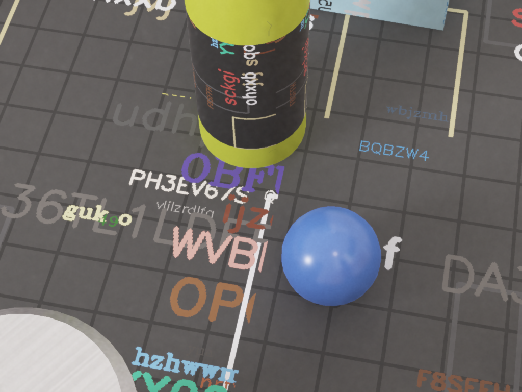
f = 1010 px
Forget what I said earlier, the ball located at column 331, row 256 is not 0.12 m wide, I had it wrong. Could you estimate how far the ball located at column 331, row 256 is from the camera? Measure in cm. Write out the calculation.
Actual size ≈ 3.9 cm
Opposite edges: (282, 256), (380, 256)
Apparent size = 380 − 282 = 98 px
Distance from the camera = focal length × actual size ÷ apparent size = 1010 × 3.9 ÷ 98 = 40.2 cm
